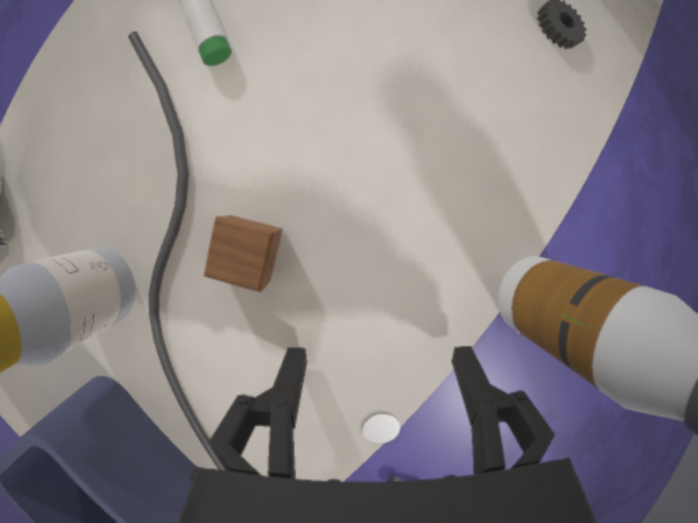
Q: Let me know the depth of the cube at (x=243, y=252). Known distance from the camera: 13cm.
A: 13cm.
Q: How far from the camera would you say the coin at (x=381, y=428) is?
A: 17.2cm.
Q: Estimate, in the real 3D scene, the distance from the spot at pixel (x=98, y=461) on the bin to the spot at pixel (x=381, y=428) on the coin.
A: 15.2cm.
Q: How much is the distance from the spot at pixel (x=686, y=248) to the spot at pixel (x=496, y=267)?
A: 19cm.
